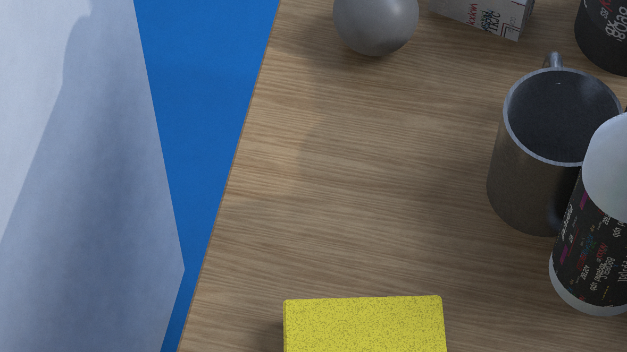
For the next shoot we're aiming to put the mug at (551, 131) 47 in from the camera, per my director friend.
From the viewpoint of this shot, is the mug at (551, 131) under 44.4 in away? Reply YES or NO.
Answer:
YES
